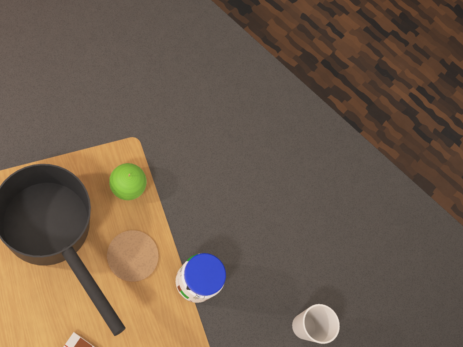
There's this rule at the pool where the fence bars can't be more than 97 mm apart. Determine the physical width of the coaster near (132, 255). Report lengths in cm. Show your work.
Depth ≈ 100.6 cm
Edges: (107, 255), (158, 255)
Apparent size = 158 - 107 = 51 px
Focal length ≈ 530 px
Actual size = depth · apparent size / focal length = 100.6 · 51 / 530 = 9.7 cm
